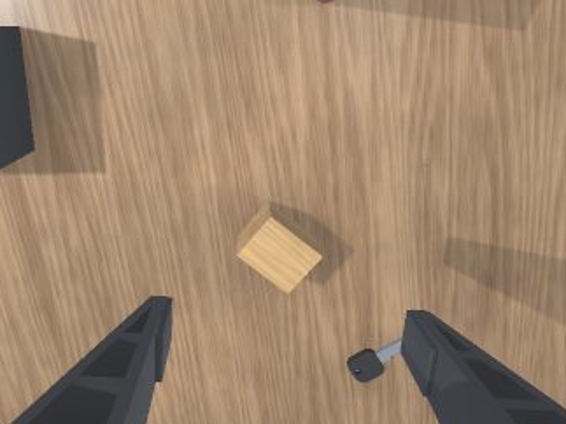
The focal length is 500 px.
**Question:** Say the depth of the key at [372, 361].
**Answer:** 12 inches

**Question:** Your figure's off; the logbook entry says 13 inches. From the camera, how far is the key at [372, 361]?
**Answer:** 13 inches

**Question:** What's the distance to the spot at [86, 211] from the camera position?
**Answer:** 11.3 inches

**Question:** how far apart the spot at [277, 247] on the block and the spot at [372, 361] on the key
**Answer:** 4.4 inches

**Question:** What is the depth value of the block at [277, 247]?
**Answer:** 10.8 inches

